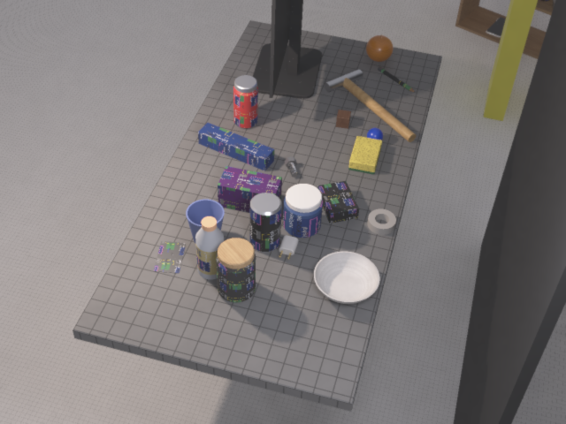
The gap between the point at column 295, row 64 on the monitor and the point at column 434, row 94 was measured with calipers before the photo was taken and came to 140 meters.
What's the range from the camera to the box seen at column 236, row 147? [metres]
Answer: 1.96 meters.
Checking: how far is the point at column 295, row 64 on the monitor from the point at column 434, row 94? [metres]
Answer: Roughly 1.31 meters. The 140 meters figure must have the wrong number or unit.
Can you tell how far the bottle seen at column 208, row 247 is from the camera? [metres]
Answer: 1.65 meters.
